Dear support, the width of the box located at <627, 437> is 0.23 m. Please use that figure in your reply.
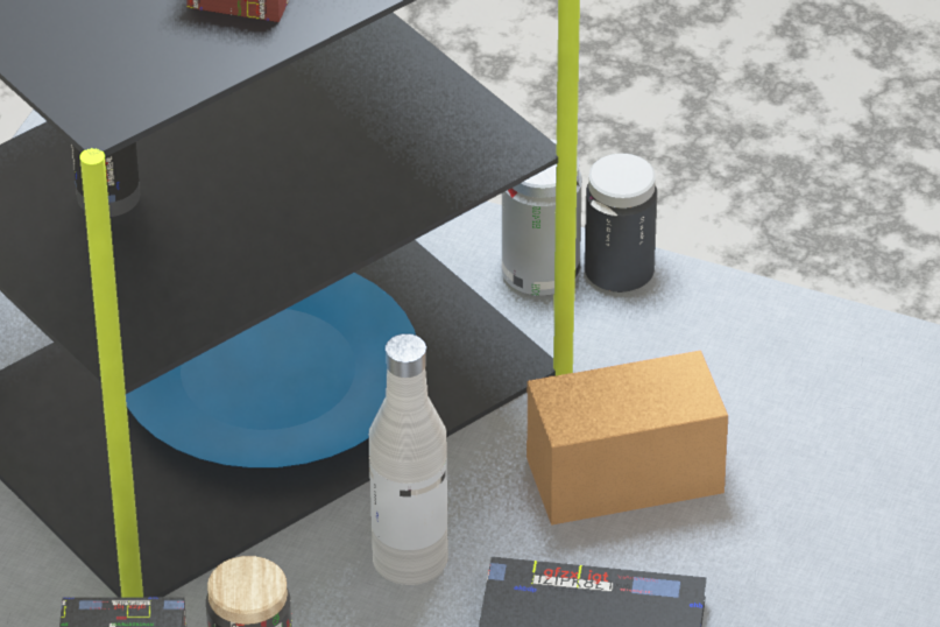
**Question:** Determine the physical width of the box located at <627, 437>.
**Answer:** 0.23 m.

